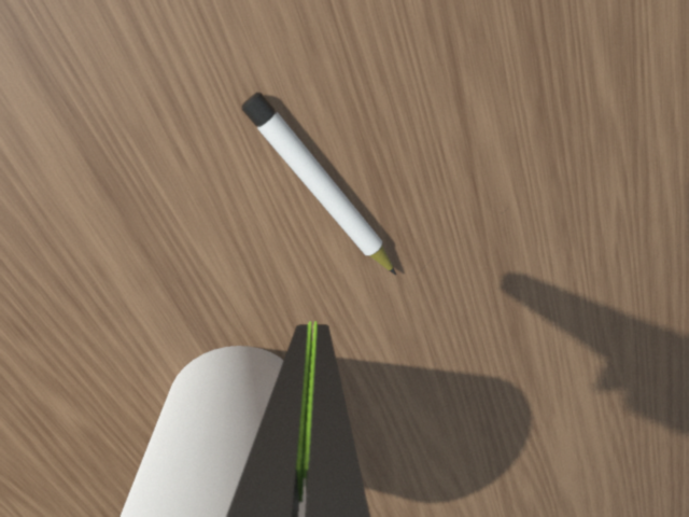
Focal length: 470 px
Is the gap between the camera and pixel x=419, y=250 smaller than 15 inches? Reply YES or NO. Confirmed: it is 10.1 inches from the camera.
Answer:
YES.
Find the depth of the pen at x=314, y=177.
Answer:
8.5 inches.
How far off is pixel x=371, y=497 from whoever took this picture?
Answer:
12.8 inches.
